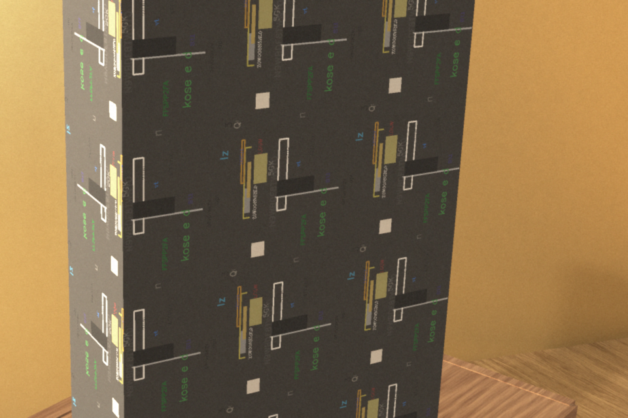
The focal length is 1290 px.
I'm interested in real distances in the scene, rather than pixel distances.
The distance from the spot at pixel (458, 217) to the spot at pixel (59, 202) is 1228 millimeters.
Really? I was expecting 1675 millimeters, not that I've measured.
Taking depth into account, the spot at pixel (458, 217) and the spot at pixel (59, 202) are 1228 millimeters apart.
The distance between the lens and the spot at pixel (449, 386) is 772 millimeters.
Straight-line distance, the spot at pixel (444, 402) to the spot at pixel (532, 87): 3215 millimeters.
